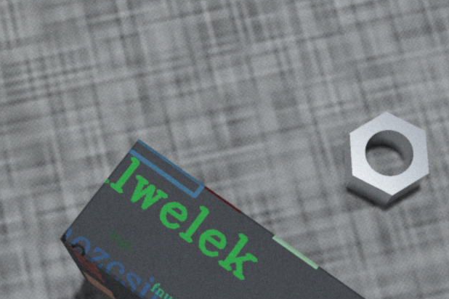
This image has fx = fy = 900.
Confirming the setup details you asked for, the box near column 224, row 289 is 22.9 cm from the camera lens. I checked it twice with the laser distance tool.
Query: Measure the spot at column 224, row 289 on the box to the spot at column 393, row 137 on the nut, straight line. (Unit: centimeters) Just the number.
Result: 9.2
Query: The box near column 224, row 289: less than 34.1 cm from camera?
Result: yes
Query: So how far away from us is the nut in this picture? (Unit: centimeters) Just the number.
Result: 28.6
